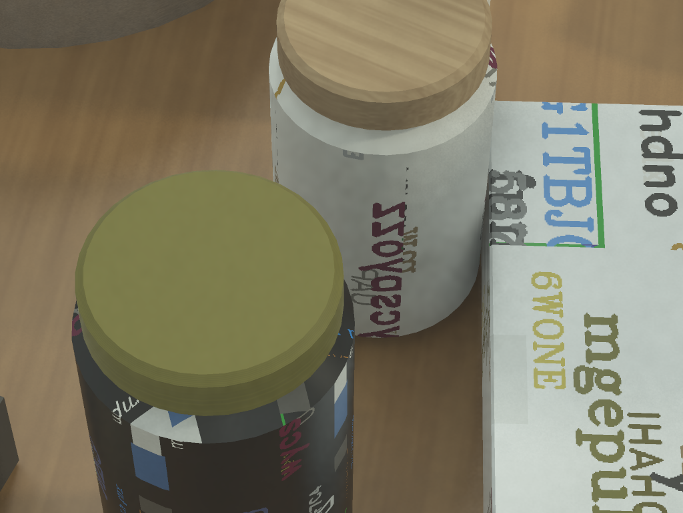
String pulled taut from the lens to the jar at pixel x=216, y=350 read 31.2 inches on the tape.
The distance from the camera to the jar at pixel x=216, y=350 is 31.2 inches.
